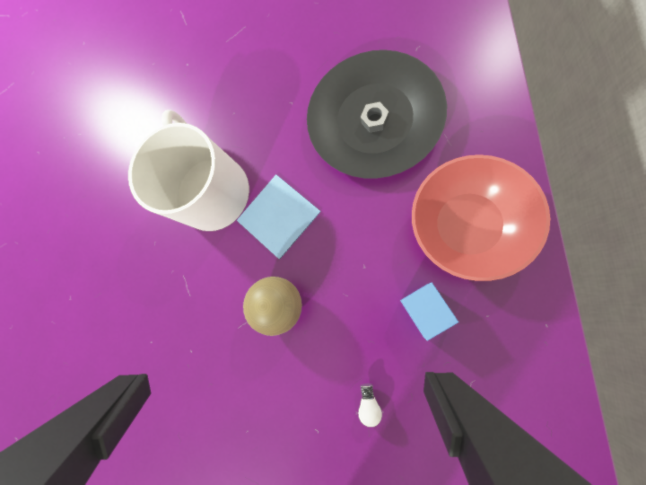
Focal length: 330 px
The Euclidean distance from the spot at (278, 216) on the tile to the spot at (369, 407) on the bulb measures 21 centimeters.
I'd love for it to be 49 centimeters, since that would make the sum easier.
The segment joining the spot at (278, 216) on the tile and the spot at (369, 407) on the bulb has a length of 21 centimeters.
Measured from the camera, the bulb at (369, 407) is 30 centimeters away.
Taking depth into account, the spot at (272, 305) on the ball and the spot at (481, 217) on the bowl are 22 centimeters apart.
